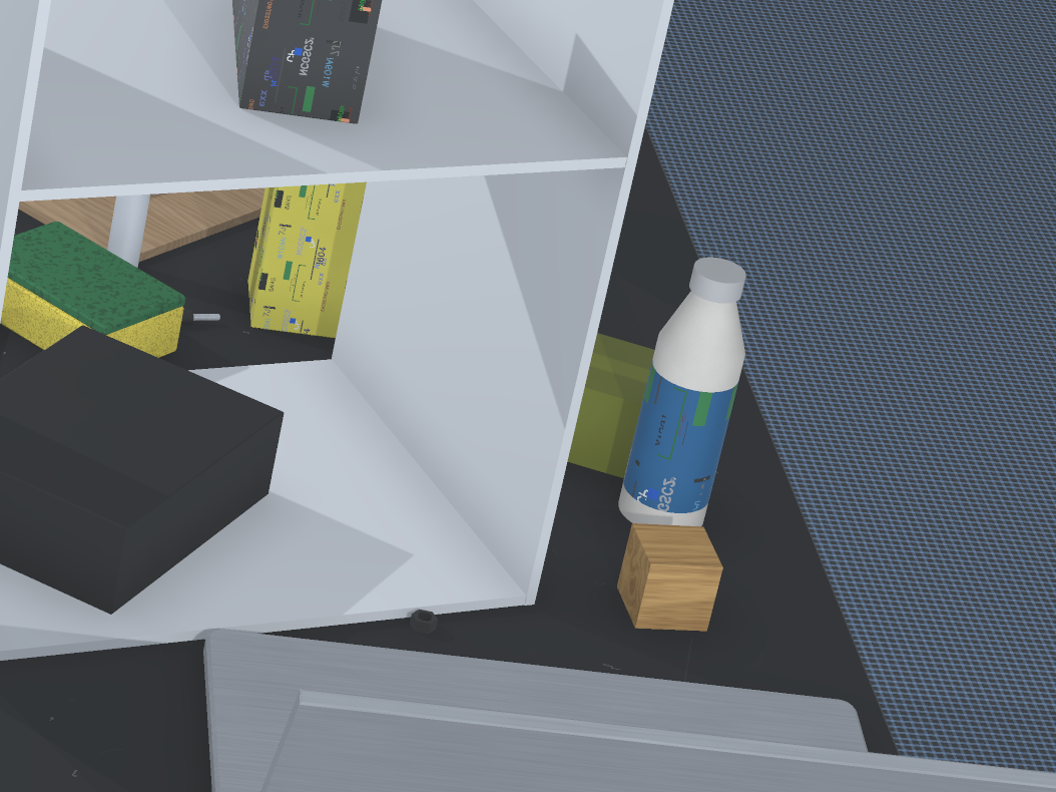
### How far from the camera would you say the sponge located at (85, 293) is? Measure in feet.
8.7 ft.

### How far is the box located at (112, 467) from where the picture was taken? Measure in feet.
8 ft.

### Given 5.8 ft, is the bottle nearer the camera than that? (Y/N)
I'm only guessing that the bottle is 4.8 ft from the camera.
N.

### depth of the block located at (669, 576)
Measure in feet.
8.2 ft.

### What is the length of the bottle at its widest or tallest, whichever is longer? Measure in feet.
0.5 ft.

